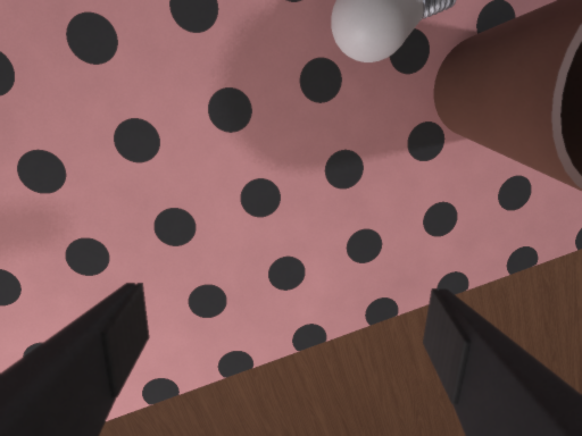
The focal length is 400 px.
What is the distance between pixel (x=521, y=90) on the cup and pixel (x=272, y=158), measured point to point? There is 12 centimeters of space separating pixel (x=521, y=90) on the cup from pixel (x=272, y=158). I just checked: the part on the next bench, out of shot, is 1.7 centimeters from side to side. 12 centimeters
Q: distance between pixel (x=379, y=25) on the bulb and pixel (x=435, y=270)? 15.5 centimeters
